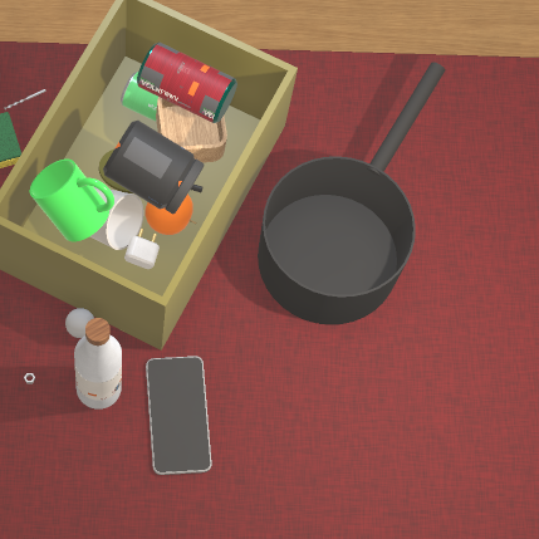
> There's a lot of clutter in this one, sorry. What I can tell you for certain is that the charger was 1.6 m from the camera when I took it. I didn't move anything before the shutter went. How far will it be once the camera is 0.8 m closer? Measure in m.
0.8
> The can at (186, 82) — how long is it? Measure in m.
0.09
